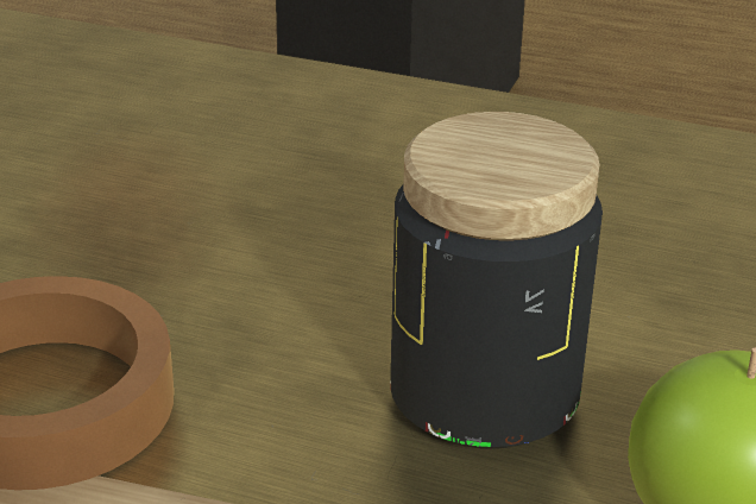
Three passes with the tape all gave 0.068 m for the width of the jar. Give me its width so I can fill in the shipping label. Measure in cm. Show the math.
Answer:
Actual size ≈ 6.8 cm (from the question)
No estimate is needed, so the answer is 6.8 cm.
